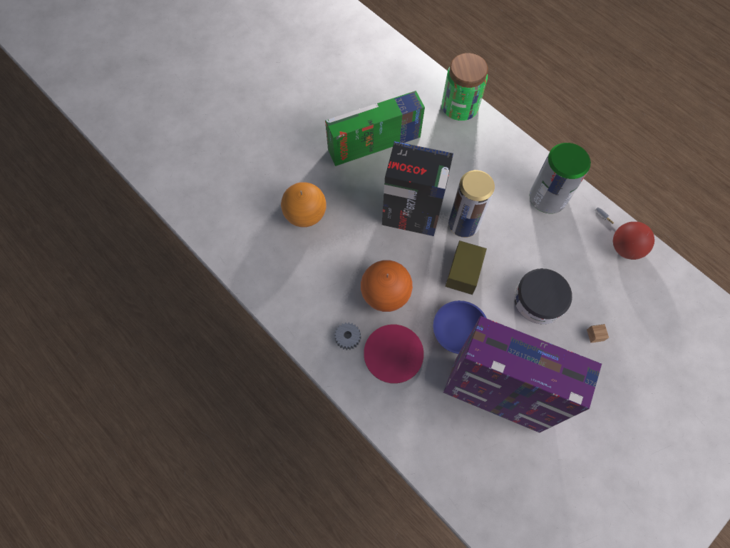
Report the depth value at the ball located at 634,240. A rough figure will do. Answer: 95 centimetres
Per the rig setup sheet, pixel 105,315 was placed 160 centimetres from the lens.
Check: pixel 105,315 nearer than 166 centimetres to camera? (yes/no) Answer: Yes
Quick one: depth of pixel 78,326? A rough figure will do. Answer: 159 centimetres
